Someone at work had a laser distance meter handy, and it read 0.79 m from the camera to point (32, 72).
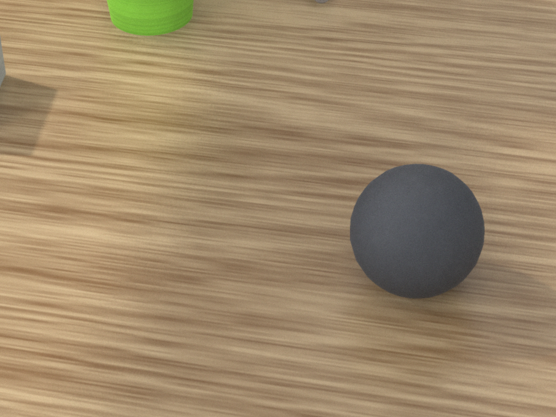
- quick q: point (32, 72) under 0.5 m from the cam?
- no
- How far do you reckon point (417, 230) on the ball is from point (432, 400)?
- 0.07 m
